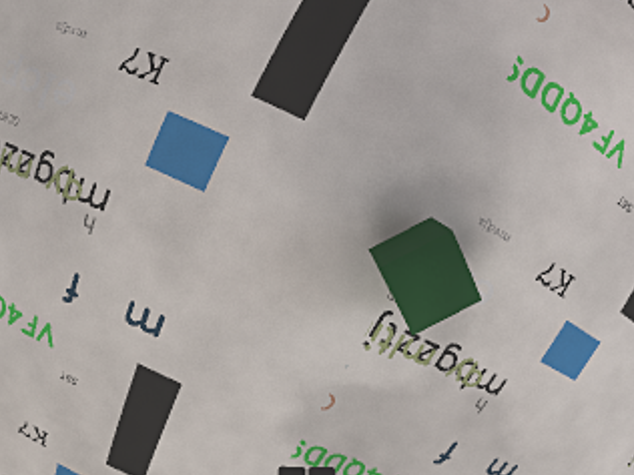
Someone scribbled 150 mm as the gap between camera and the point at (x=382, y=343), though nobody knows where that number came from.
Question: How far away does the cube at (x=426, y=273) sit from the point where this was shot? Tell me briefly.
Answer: Somewhere near 162 mm.

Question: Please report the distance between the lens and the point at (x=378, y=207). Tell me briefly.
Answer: The point at (x=378, y=207) sits about 188 mm away.

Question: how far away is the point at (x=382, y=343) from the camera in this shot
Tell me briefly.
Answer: Its depth is about 200 mm.

